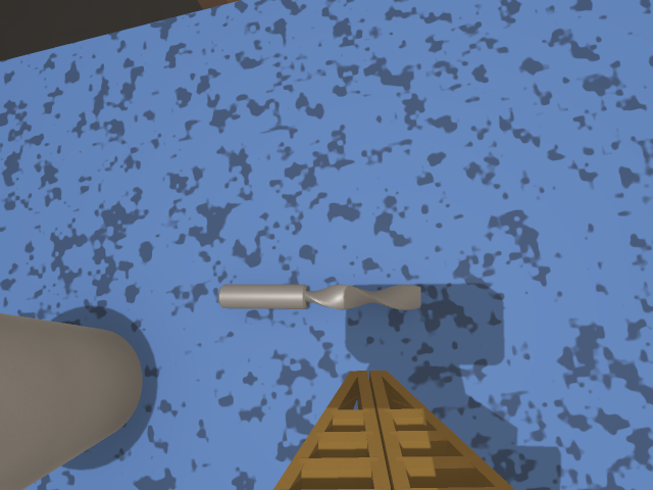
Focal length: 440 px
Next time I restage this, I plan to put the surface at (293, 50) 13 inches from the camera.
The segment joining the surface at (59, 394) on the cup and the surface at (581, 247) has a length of 7.9 inches.
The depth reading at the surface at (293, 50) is 8.6 inches.
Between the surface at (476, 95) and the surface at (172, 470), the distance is 8.4 inches.
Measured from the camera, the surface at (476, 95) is 7.8 inches away.
